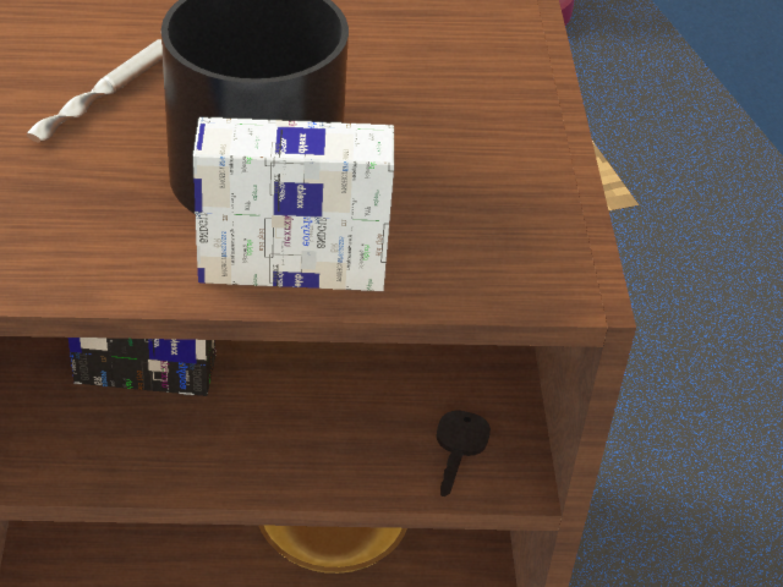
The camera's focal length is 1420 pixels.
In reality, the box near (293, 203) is 8.2 cm wide.
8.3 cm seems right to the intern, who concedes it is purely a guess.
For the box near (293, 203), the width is 8.2 cm.
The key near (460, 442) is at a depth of 73.2 cm.
